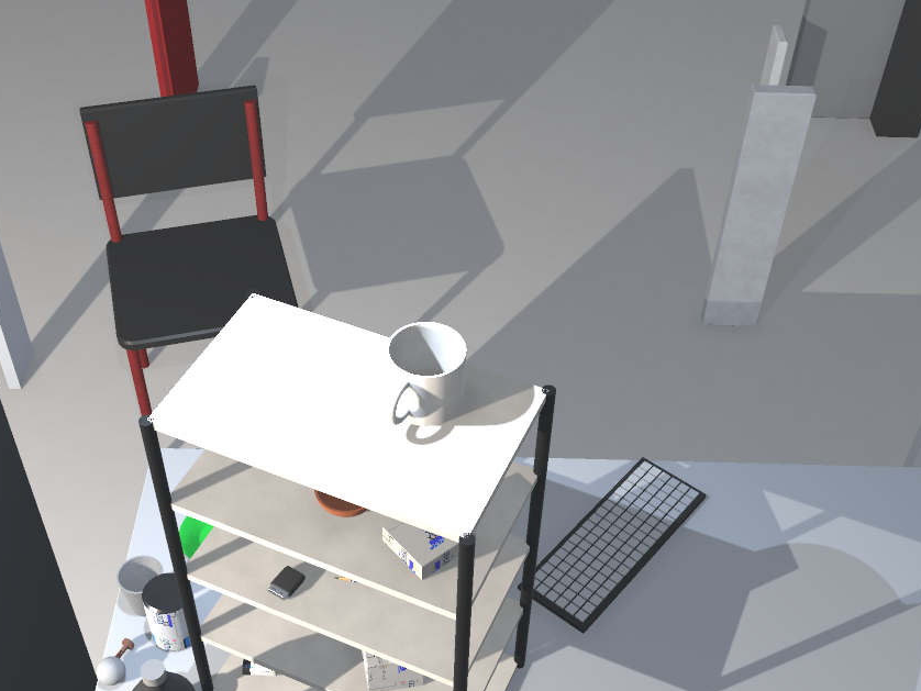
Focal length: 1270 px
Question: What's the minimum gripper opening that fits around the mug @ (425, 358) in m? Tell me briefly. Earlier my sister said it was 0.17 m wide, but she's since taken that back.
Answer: Approximately 0.09 m.

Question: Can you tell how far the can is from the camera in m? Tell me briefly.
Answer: Somewhere near 1.87 m.

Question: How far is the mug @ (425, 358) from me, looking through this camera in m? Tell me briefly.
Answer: The depth is 1.5 m.

